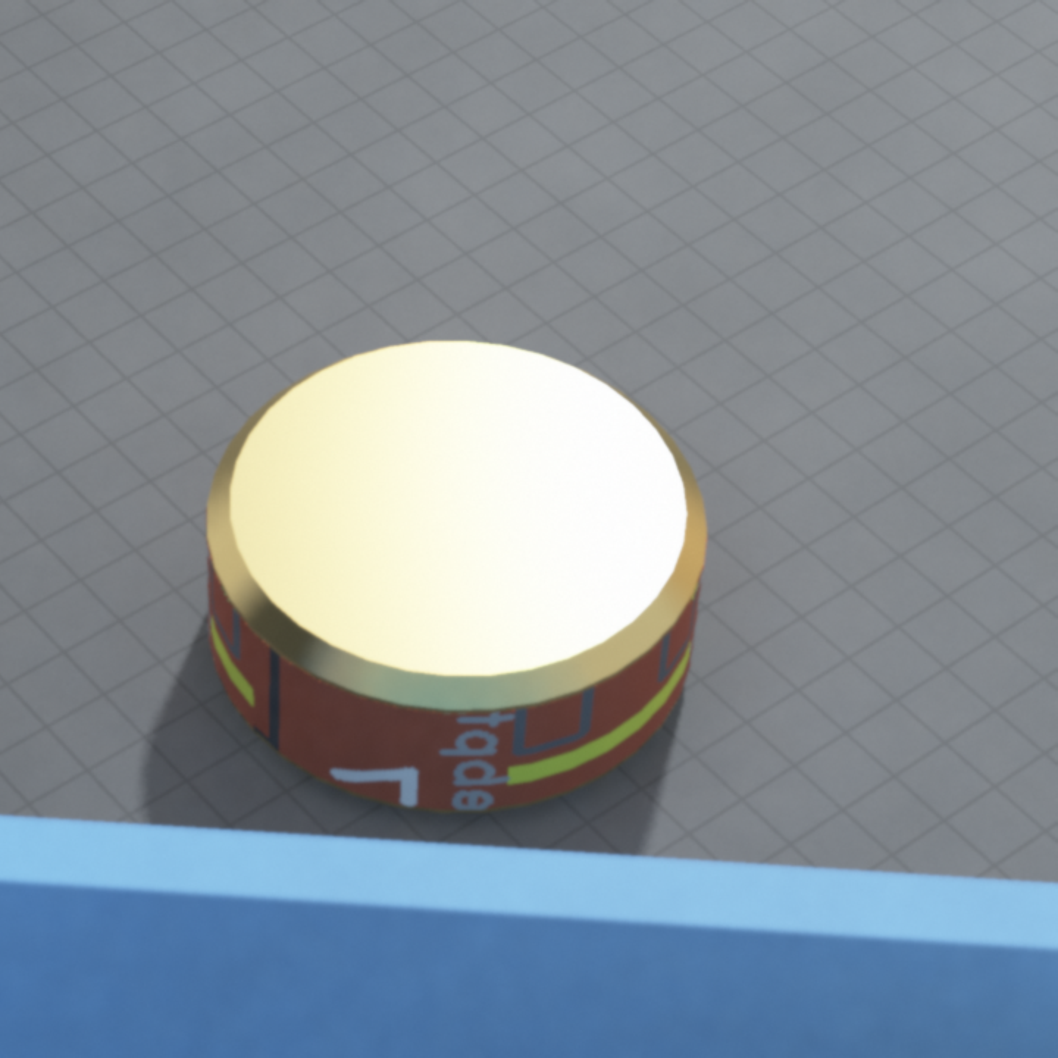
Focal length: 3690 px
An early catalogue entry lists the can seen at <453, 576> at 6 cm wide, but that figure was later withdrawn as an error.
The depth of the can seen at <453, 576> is 61.2 cm.
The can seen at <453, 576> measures 8.3 cm across.
